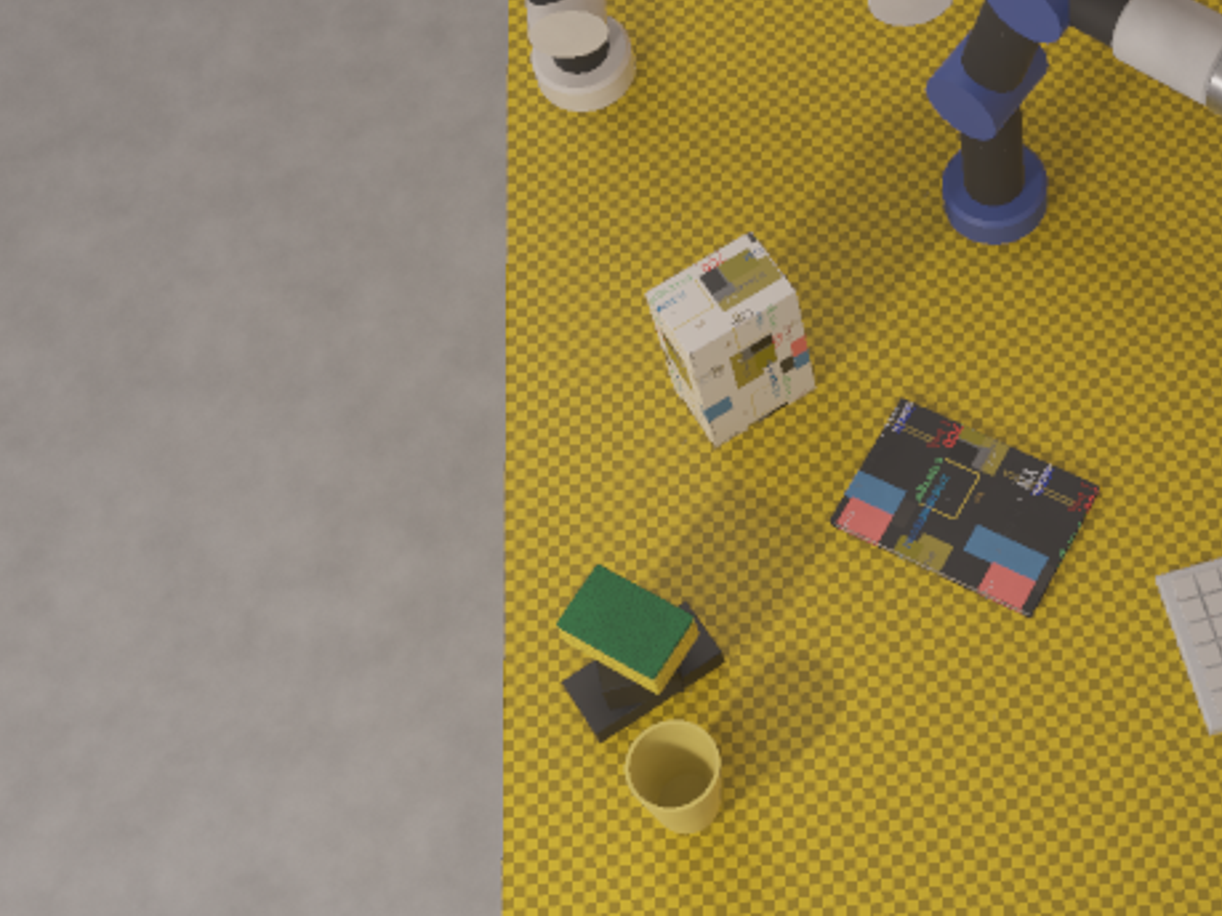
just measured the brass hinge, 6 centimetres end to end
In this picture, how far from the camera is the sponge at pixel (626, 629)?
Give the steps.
Real size ~ 9.2 cm
Edge pixels: (574, 597), (680, 657)
Apparent size = sqrt((680 - 574)**2 + (657 - 597)**2) = 122 px
Focal length ~ 2670 px
Depth = focal length * real size / apparent size = 2670 * 9.2 / 122 = 201.3 cm
